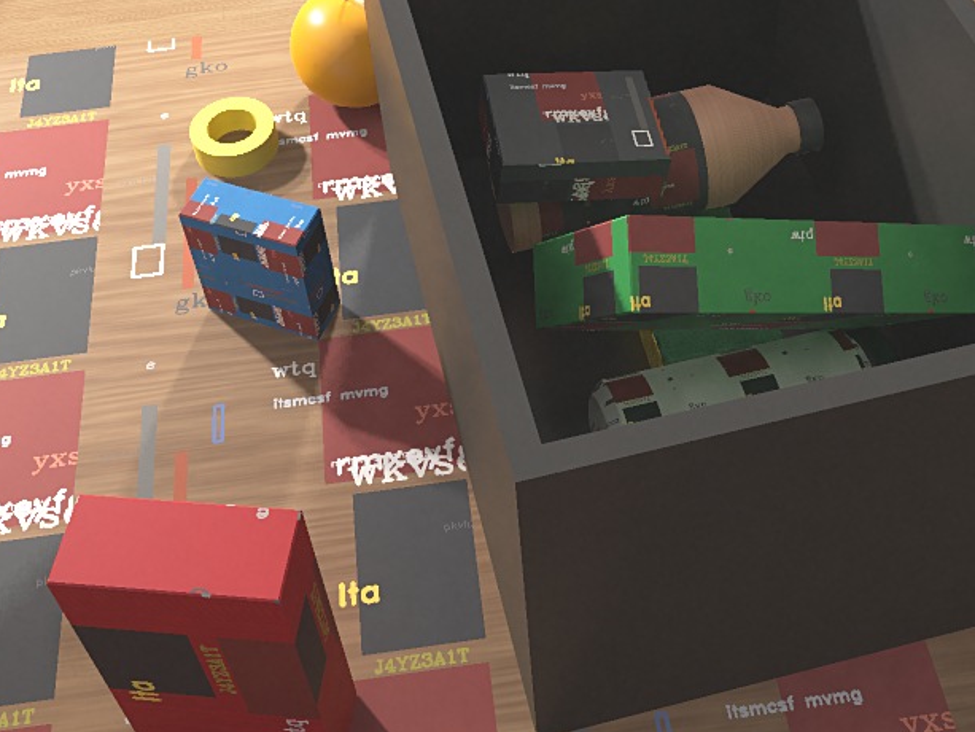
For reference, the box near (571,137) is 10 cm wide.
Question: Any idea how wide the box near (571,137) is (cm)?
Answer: 10 cm

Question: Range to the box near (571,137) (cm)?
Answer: about 78.5 cm

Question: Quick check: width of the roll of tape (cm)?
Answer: about 5.8 cm

